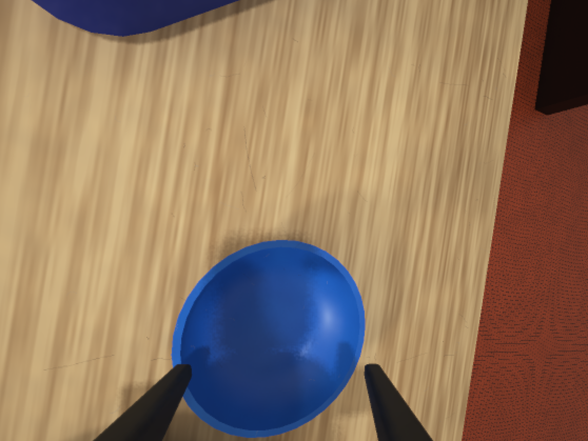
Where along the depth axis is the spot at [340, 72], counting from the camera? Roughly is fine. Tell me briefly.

Roughly 17 cm.

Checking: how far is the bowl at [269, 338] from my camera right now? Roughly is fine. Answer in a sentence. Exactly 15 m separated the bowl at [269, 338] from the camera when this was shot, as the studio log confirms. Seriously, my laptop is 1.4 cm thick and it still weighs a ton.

That 15 m doesn't fit this picture. I'd estimate 15 cm.

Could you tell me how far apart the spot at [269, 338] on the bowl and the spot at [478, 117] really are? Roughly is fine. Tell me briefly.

roughly 19 cm

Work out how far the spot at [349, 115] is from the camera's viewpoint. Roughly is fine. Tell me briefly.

Roughly 17 cm from the viewpoint.

